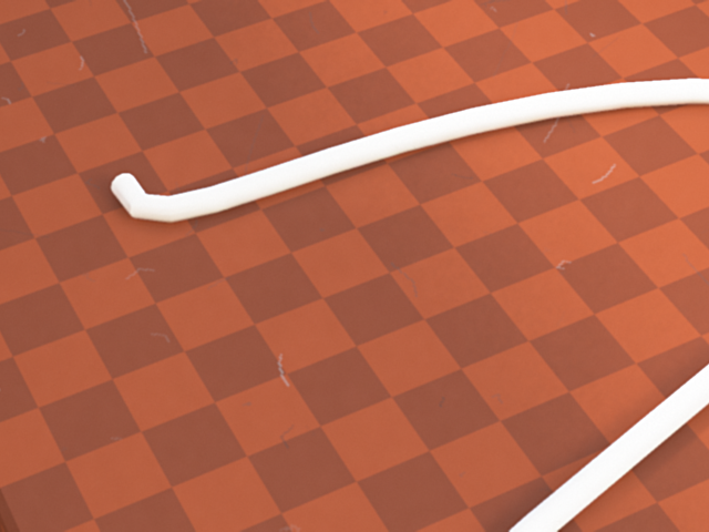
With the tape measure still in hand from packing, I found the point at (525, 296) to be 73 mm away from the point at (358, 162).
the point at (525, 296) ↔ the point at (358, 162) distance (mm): 73
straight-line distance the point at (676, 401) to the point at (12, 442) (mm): 175
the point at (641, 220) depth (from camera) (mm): 524
